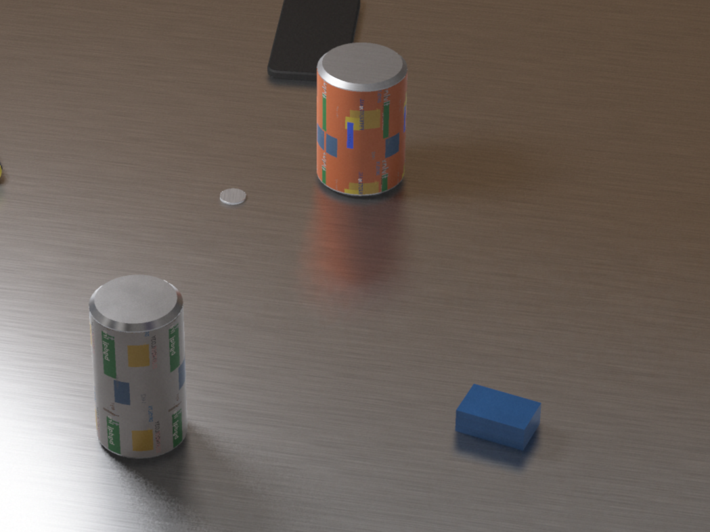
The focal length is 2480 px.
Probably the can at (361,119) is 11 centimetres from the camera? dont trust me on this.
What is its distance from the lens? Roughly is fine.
Approx. 201 centimetres
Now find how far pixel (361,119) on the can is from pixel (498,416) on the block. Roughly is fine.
Approx. 33 centimetres
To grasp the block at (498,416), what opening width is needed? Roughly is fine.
Approx. 4 centimetres
